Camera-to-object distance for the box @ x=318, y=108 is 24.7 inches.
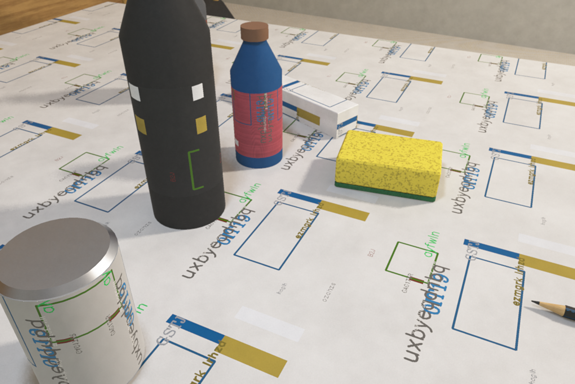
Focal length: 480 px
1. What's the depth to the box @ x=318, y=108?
24.7 inches
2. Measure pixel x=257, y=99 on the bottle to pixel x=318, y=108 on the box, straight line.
about 5.2 inches
